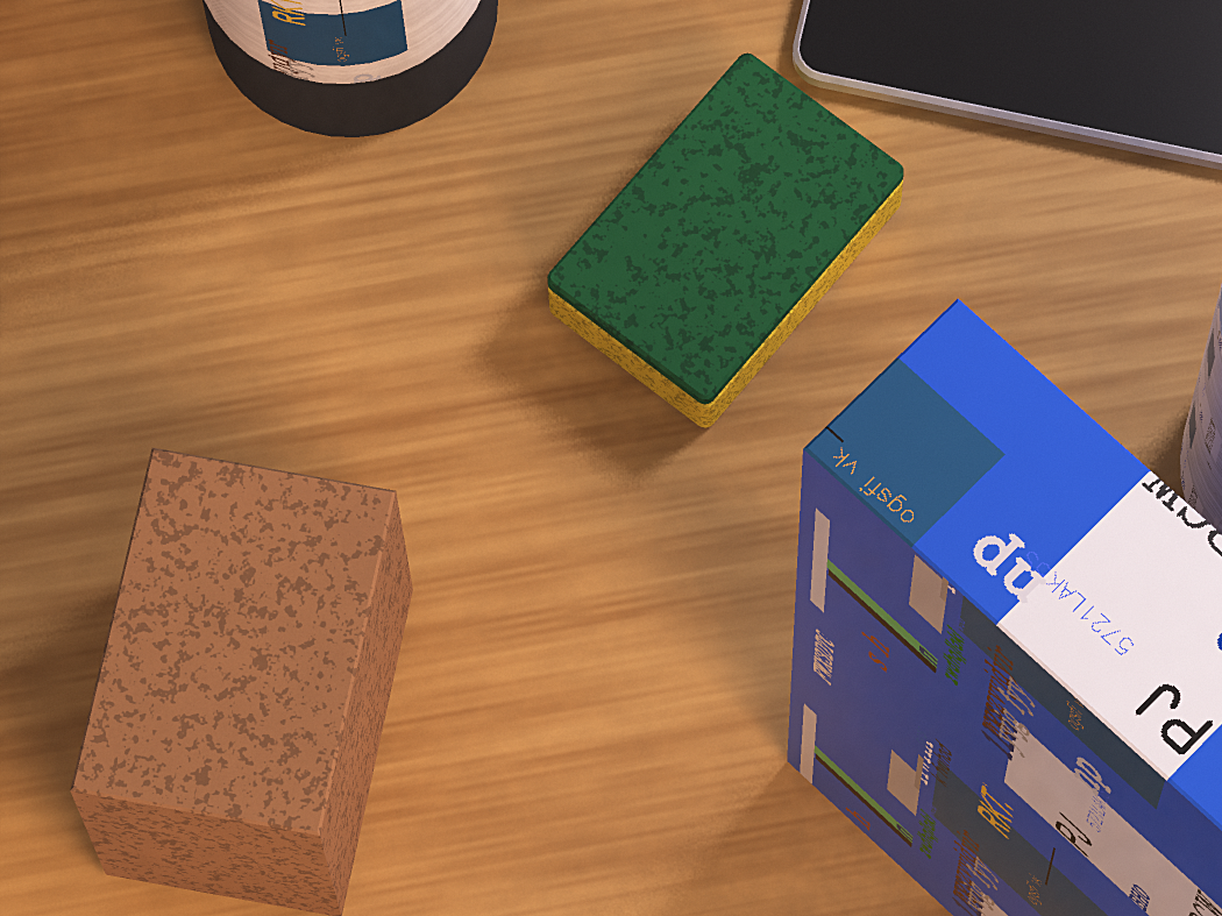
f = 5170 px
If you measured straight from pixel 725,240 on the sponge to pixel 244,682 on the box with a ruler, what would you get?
roughly 0.21 m
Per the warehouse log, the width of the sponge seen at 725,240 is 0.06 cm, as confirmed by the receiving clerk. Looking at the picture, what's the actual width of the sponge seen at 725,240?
That 0.06 cm doesn't fit this picture. I'd estimate 0.06 m.
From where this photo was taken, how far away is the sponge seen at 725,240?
I'd estimate 1.51 m.
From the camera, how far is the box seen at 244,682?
Roughly 1.4 m.
